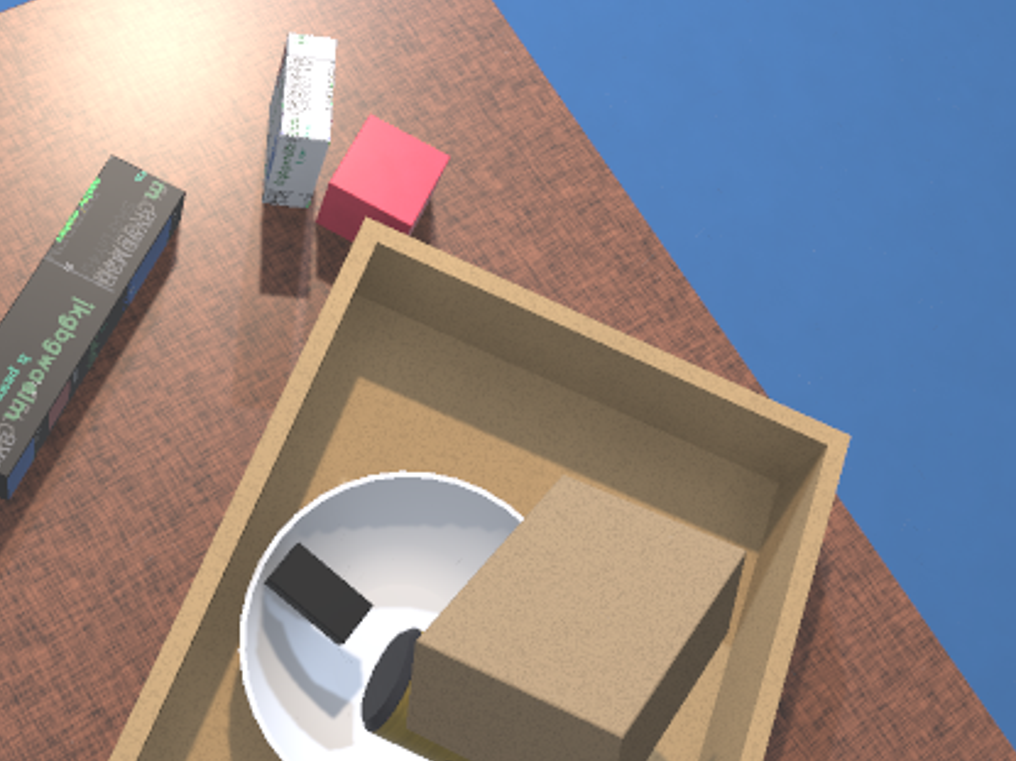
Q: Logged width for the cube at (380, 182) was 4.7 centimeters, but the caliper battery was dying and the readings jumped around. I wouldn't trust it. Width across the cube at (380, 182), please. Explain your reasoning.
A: Depth ≈ 97.5 cm
Endpoints: (340, 166), (422, 210)
Apparent size = √((422 - 340)² + (210 - 166)²) = 93 px
Focal length ≈ 1700 px
Actual size = depth · apparent size / focal length = 97.5 · 93 / 1700 = 5.3 cm
